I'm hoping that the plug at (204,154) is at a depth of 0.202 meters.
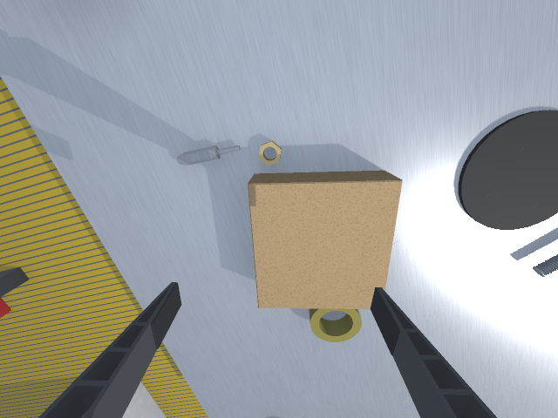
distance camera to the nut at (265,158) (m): 0.181
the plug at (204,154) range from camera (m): 0.178
